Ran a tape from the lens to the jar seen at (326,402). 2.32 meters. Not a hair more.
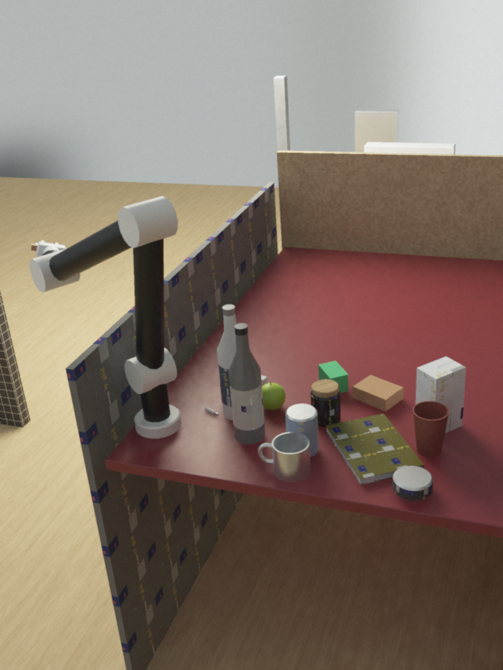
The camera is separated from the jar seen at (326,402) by 2.32 meters.
